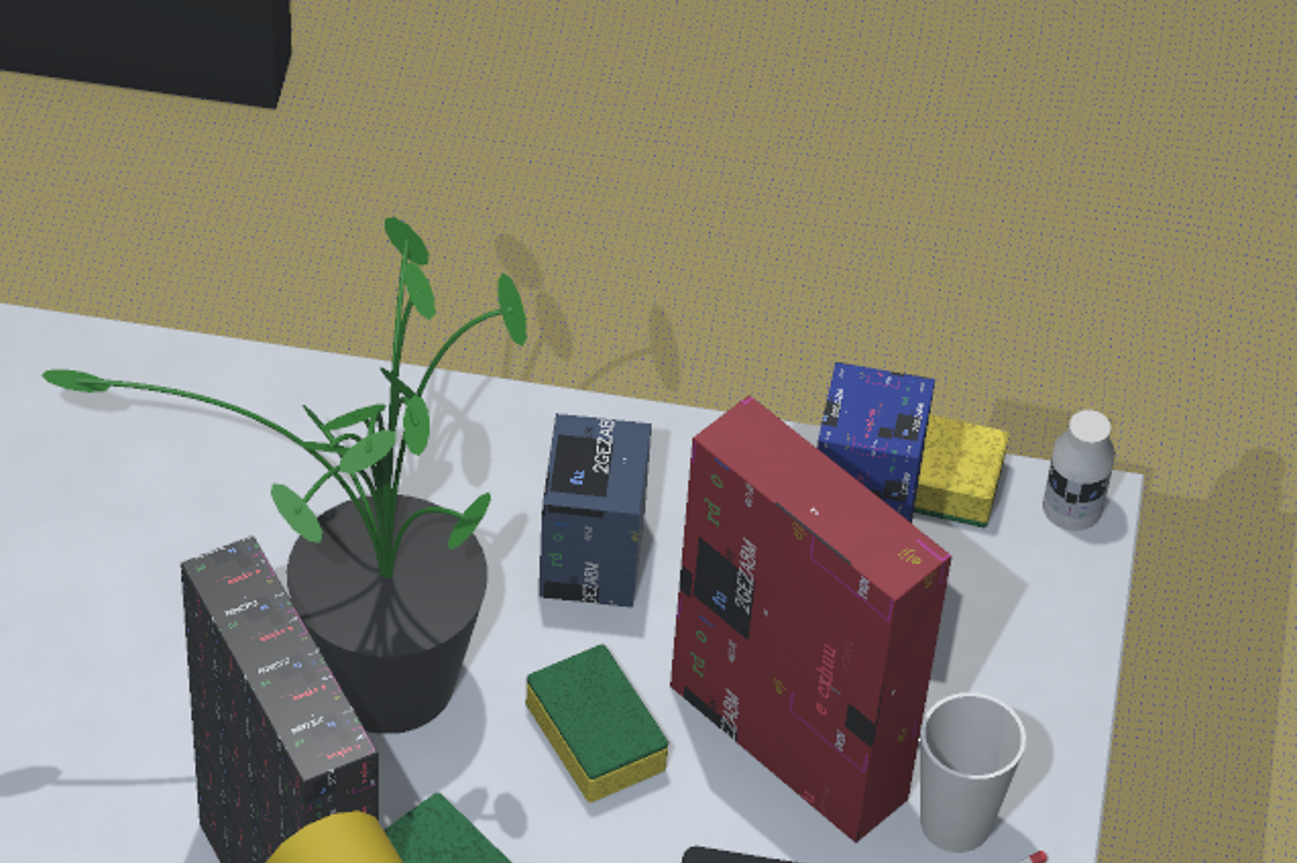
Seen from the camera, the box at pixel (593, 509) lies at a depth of 307 cm.
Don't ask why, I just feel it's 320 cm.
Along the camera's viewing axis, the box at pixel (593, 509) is 307 cm out.
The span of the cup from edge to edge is 6 cm.
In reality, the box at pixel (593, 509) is 7 cm wide.
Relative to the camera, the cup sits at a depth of 303 cm.
